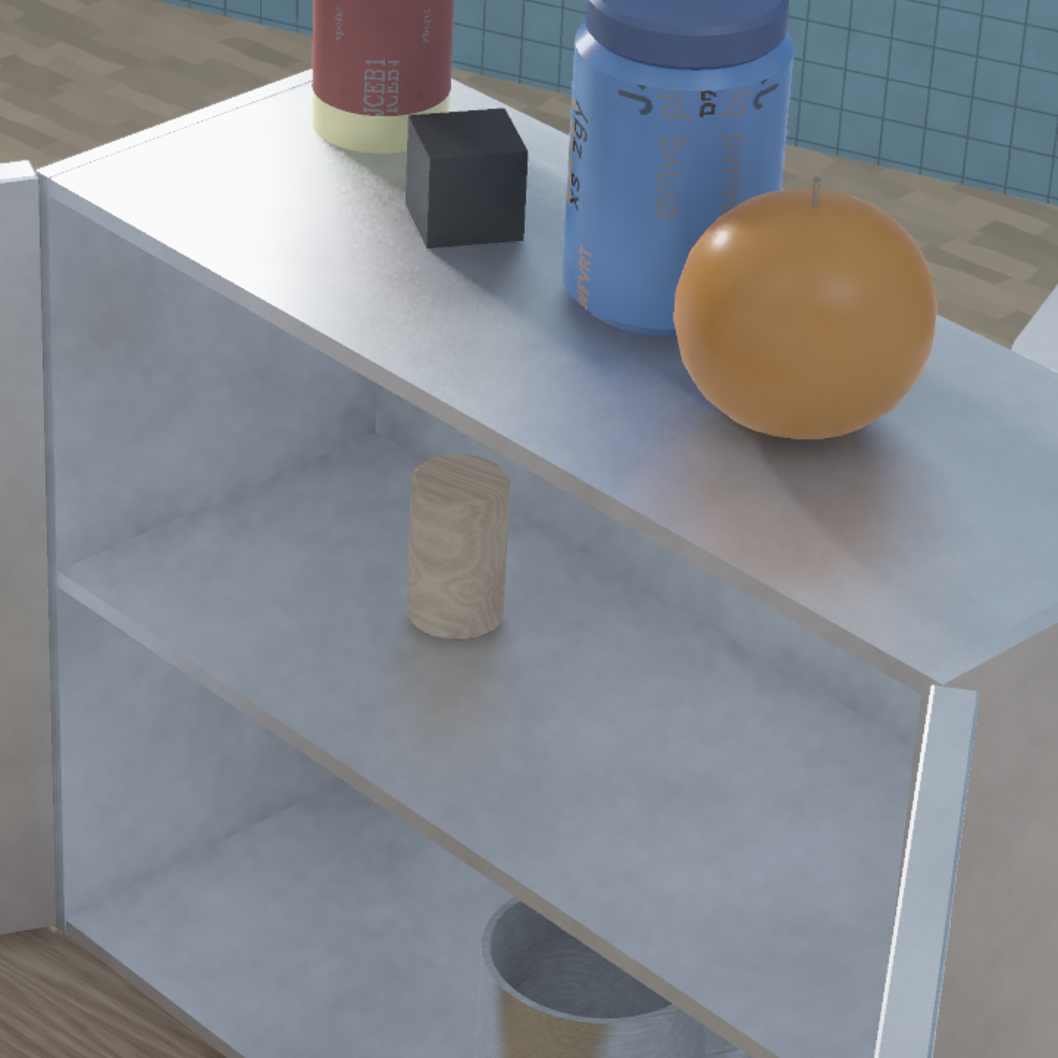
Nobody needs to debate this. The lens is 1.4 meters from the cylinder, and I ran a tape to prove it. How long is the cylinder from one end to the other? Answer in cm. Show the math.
Depth = 140.0 cm (as stated)
Edge pixels: (454, 638), (461, 455)
Size in pixels = √((461 - 454)² + (638 - 455)²) = 183 px
Focal length ≈ 3880 px
Actual size = depth · size in pixels / focal length = 140.0 · 183 / 3880 = 6.6 cm
